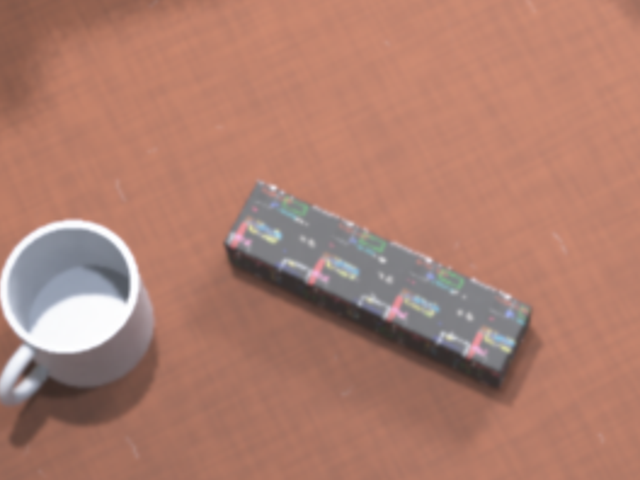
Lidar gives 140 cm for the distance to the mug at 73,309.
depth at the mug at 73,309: 140 cm
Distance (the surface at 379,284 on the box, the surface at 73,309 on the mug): 20 cm
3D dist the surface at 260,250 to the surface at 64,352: 14 cm
